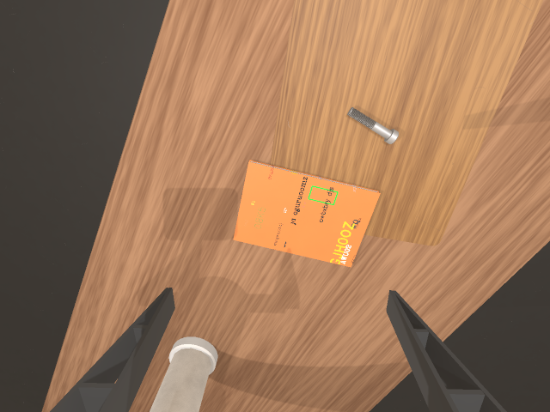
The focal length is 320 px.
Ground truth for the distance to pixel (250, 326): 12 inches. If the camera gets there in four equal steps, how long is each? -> 3 inches
